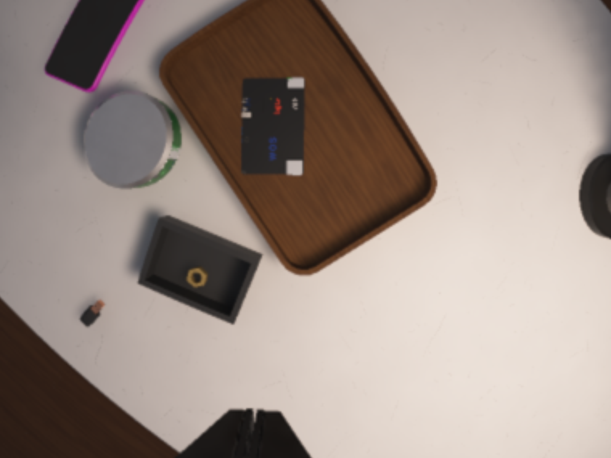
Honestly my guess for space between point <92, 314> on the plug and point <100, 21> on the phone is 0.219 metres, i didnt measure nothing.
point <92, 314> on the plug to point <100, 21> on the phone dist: 0.285 metres
